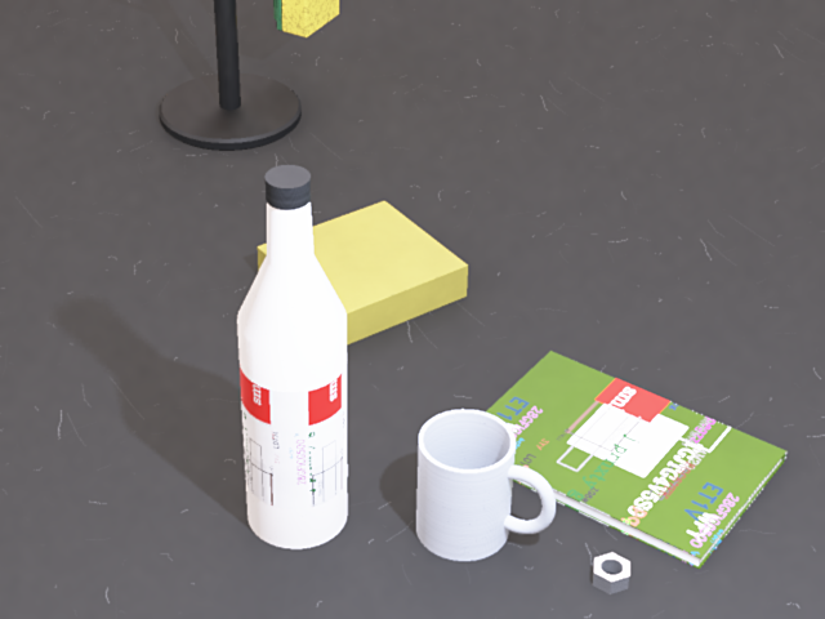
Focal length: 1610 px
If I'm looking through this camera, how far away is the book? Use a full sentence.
The camera sees the book at a depth of 1.278 metres.
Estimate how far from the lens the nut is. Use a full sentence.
The distance between the lens and the nut is 1.187 metres.
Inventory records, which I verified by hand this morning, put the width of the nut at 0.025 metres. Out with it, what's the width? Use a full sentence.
Width-wise, the nut comes in at 0.025 metres.
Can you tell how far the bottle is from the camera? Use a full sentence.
The z-distance from the camera to the bottle is 1.099 metres.
